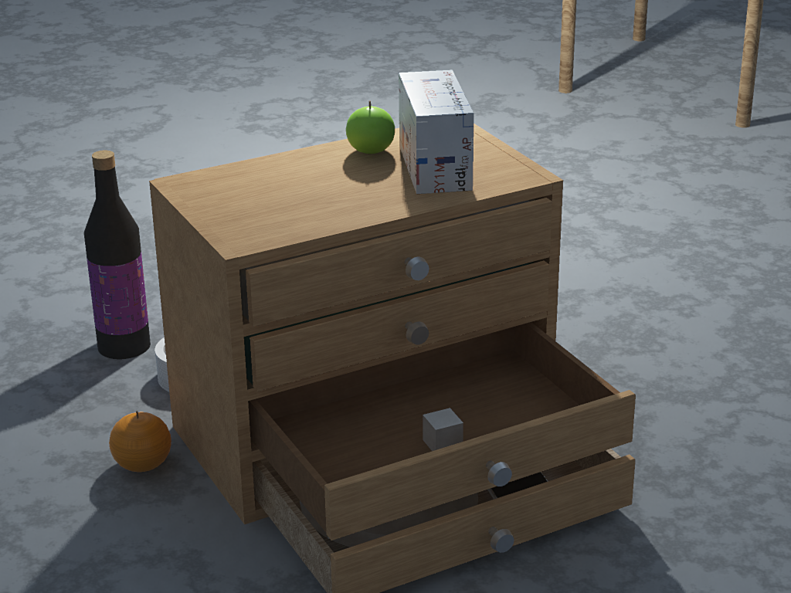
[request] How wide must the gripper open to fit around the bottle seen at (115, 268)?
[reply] 7 centimeters
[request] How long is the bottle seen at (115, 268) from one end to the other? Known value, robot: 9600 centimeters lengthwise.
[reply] It looks closer to 31 centimeters, so I'd double-check that 9600 centimeters.
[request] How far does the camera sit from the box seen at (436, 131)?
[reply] 174 centimeters
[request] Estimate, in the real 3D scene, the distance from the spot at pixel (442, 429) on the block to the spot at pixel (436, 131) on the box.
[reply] 35 centimeters
